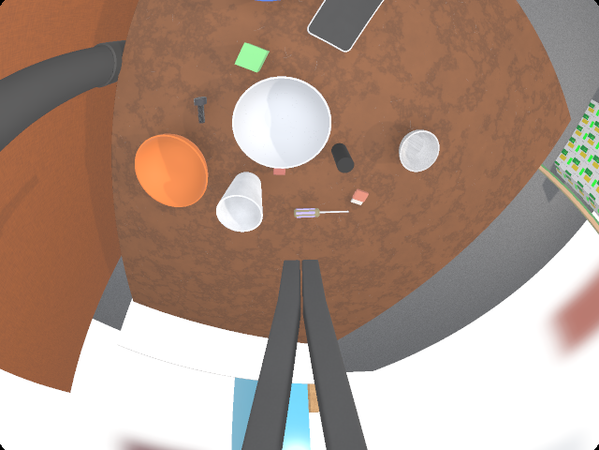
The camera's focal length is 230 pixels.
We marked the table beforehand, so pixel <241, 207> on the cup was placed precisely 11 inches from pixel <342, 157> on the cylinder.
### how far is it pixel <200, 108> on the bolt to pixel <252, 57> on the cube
Approx. 6.3 inches.

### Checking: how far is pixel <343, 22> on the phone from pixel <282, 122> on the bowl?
Approx. 10.2 inches.

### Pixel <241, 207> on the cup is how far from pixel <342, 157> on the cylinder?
11 inches.

